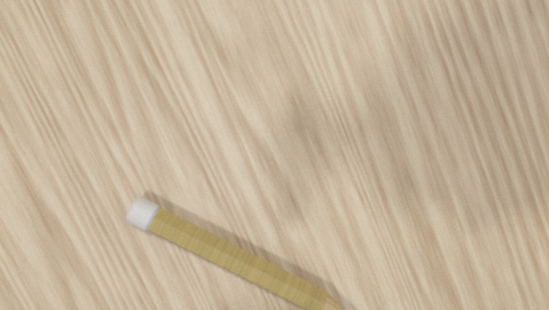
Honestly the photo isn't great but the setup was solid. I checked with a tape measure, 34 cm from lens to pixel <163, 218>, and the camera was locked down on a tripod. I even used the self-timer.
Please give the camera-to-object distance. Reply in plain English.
The camera is 34 cm from pixel <163, 218>.
